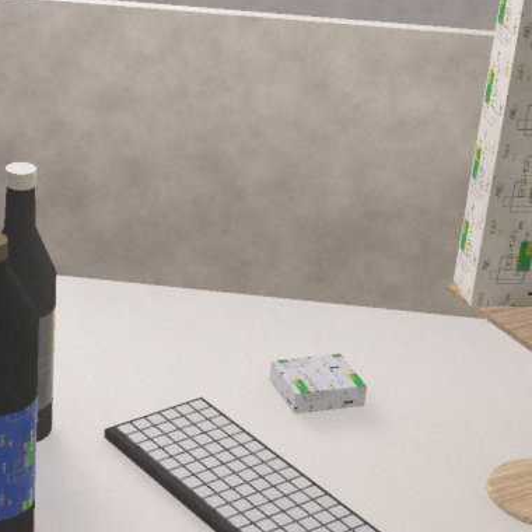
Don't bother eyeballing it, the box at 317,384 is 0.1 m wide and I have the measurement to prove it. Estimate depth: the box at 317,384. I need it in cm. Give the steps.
Physical size: about 10.0 cm (as stated)
Edge pixels: (276, 388), (360, 378)
Size in pixels = sqrt((360 - 276)^2 + (388 - 378)^2) = 85 px
Focal length: about 1530 px
Depth = focal length * physical size / size in pixels = 1530 * 10.0 / 85 = 180.0 cm
